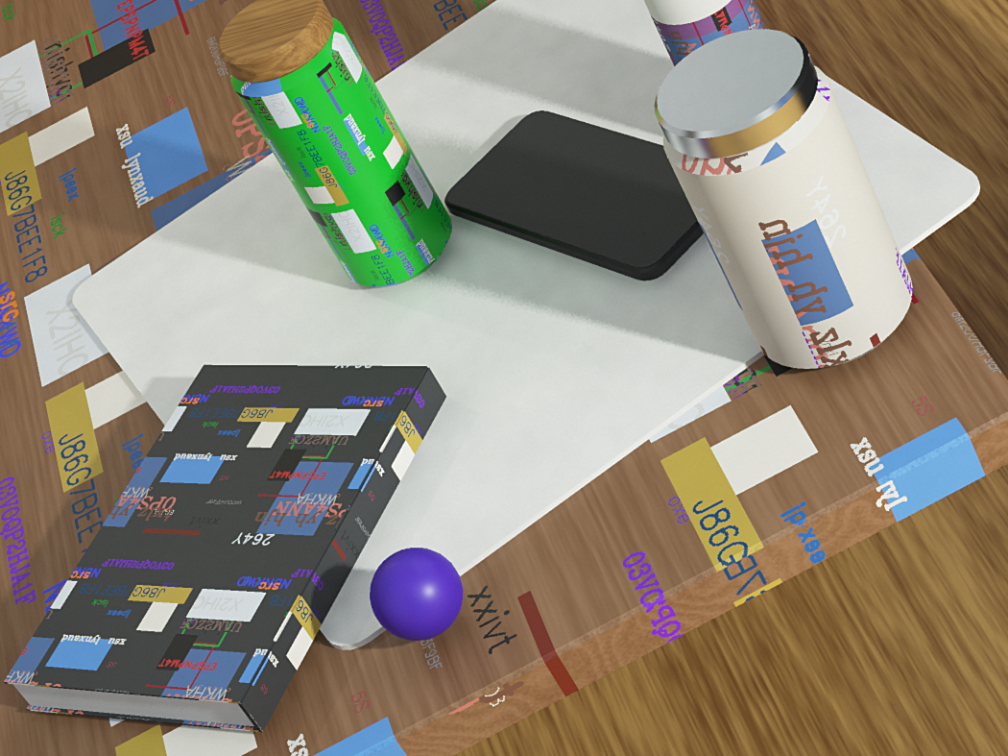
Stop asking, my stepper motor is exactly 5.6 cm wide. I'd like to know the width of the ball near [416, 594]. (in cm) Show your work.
Depth ≈ 111.1 cm
Edges: (370, 594), (462, 594)
Size in the image = 462 - 370 = 92 px
Focal length ≈ 2630 px
True size = depth * size in the image / focal length = 111.1 * 92 / 2630 = 3.9 cm
